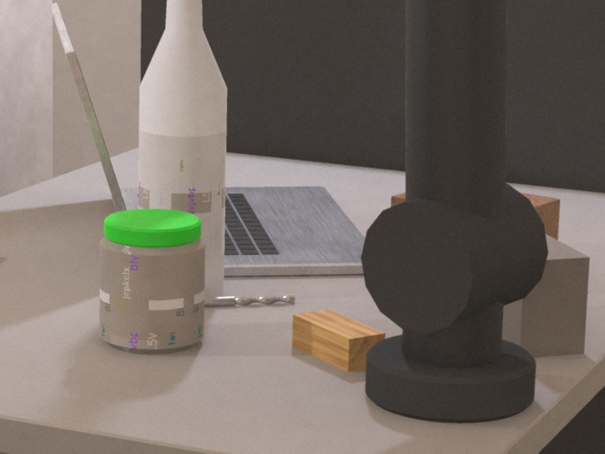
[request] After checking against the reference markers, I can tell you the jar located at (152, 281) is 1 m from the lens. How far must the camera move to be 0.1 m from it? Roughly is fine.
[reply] That would be 0.9 m.
